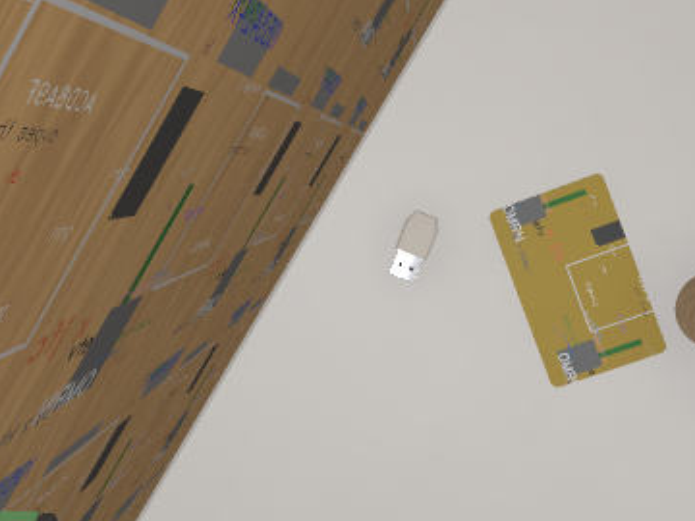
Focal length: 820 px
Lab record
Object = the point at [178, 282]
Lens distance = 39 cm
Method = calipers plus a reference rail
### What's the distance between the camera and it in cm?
39 cm.

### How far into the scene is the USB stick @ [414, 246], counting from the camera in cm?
27.9 cm.

